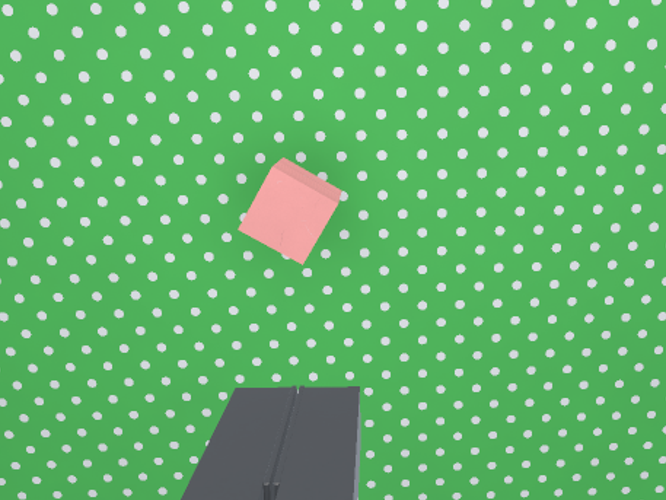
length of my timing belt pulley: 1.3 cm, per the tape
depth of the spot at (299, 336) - 33.4 cm
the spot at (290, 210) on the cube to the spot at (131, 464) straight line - 20.6 cm
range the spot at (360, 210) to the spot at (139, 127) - 12.6 cm
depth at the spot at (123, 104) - 30.3 cm
